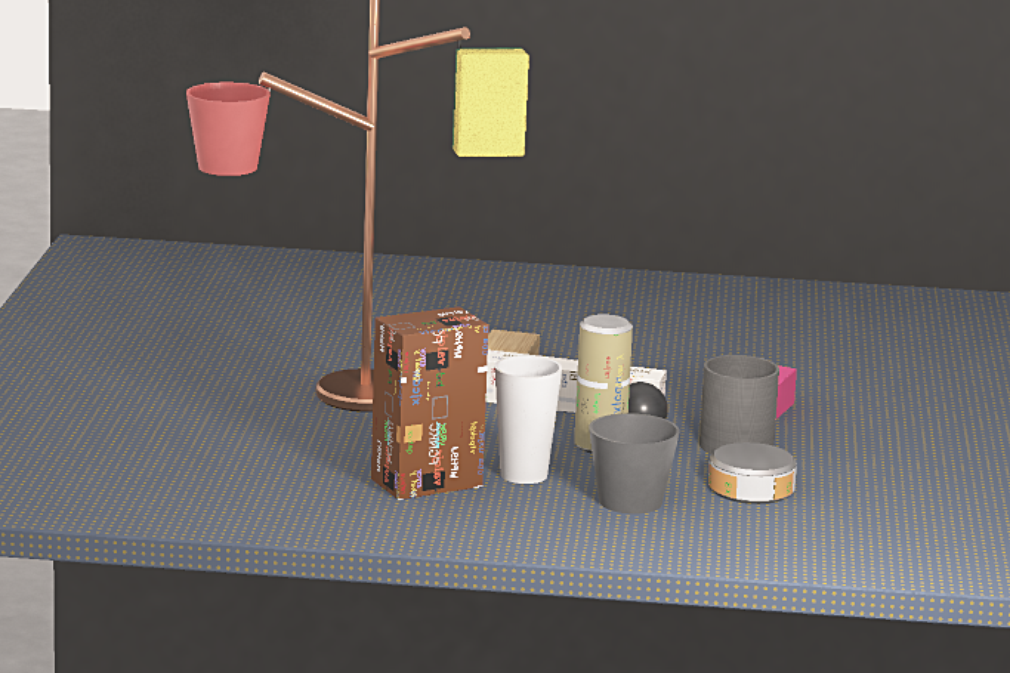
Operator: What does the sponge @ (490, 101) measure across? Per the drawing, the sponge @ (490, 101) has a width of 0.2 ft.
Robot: 0.2 ft
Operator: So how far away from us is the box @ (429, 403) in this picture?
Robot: approximately 8.3 ft
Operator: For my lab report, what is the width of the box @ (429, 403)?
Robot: approximately 0.3 ft
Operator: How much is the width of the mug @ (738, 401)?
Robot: approximately 0.2 ft
